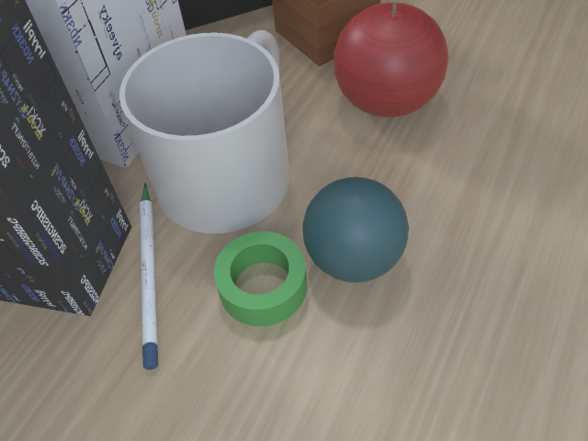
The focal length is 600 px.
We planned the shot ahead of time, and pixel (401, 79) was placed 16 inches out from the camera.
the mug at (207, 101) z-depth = 17 inches
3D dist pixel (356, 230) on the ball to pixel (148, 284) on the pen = 5 inches
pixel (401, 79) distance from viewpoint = 16 inches
